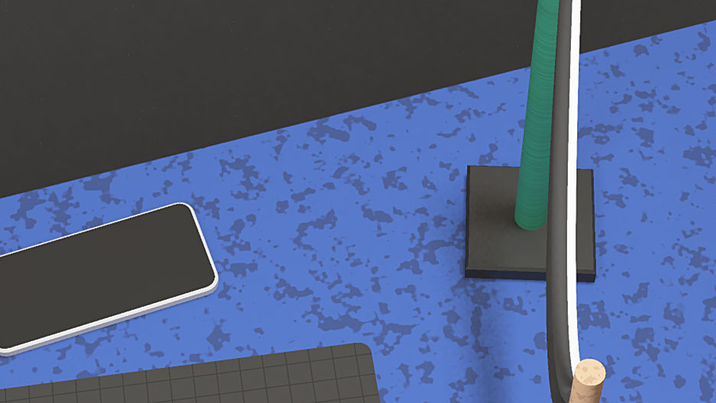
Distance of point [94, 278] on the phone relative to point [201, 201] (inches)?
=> 3.9
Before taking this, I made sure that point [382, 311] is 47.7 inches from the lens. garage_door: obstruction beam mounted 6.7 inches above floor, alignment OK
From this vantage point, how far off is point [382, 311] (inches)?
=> 47.7
